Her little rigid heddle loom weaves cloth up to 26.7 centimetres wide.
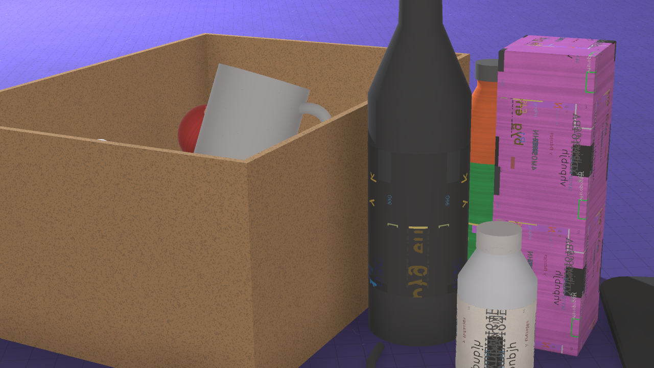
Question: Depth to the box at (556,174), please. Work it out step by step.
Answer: True size ≈ 23.0 cm
Edges: (537, 348), (558, 36)
Size in pixels = √((558 - 537)² + (348 - 36)²) = 313 px
Focal length ≈ 1070 px
Depth = focal length × true size / size in pixels = 1070 × 23.0 / 313 = 78.6 cm
